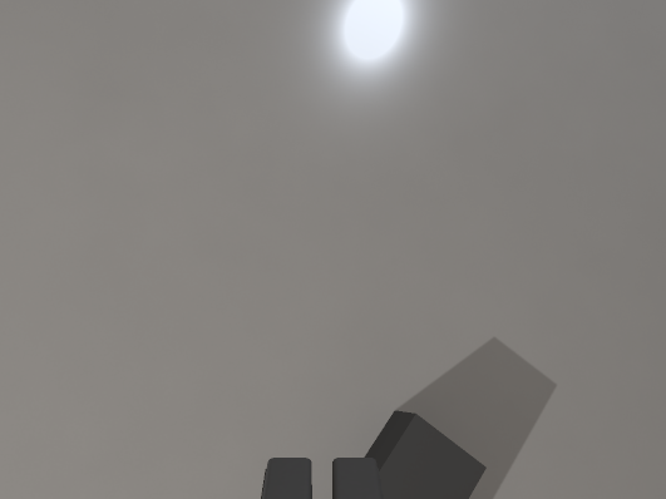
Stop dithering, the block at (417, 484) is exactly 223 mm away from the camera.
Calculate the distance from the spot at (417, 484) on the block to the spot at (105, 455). 124 mm
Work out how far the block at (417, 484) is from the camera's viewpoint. 223 mm
